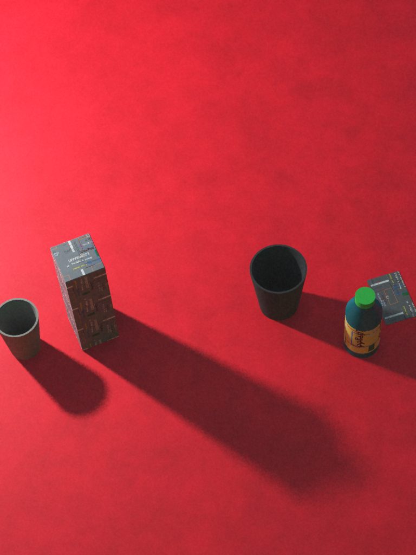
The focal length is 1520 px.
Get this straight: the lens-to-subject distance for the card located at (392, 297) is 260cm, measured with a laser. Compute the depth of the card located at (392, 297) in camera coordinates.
No need to estimate: it's 260cm.

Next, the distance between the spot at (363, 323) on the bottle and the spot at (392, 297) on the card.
Straight line: 17cm.

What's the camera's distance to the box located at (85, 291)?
That's 243cm.

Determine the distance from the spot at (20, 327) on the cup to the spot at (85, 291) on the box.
It comes to 21cm.

